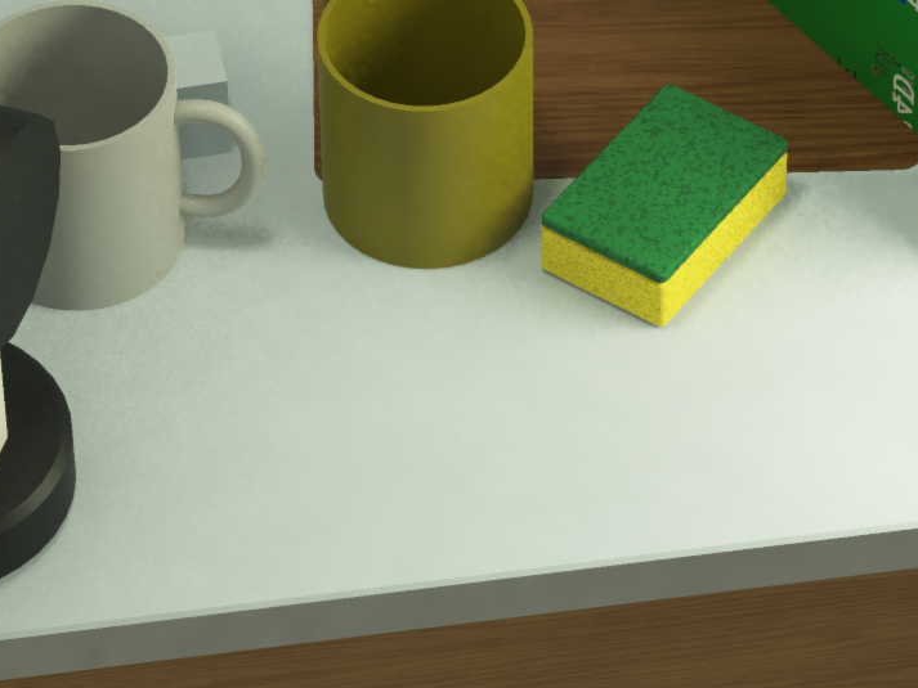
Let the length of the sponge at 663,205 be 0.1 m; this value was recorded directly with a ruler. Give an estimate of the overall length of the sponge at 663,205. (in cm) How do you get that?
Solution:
True size = 10.0 cm (your figure)
So the length is 10.0 cm.
